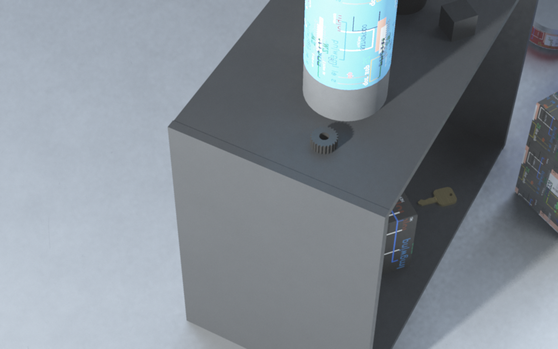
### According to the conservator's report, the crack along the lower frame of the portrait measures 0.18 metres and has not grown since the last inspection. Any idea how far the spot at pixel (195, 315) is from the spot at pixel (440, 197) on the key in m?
0.32

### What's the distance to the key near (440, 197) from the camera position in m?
1.38

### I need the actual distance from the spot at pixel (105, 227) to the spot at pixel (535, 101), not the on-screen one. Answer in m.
0.55

